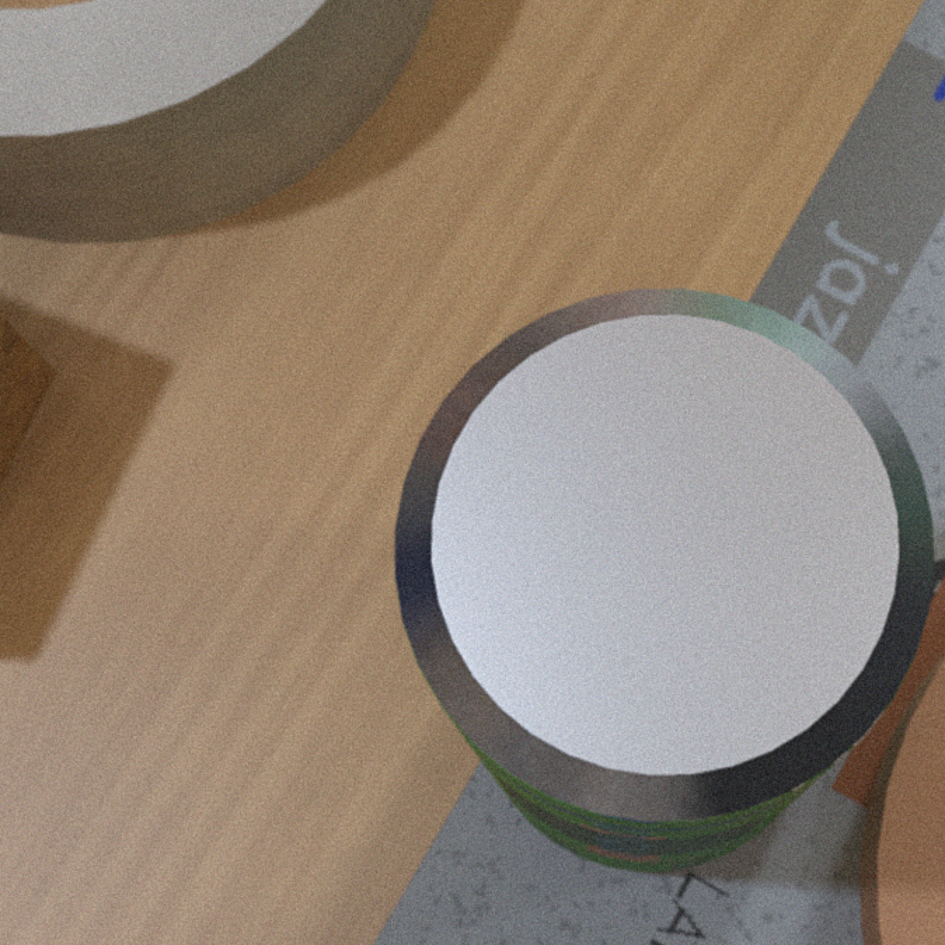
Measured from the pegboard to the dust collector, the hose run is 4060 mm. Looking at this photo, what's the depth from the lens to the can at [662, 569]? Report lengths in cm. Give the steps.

True size ≈ 5.3 cm
Edge pixels: (459, 730), (871, 386)
Size in pixels = √((871 − 459)² + (730 − 386)²) = 537 px
Focal length ≈ 2140 px
Depth = focal length × true size ÷ size in pixels = 2140 × 5.3 ÷ 537 = 21.1 cm
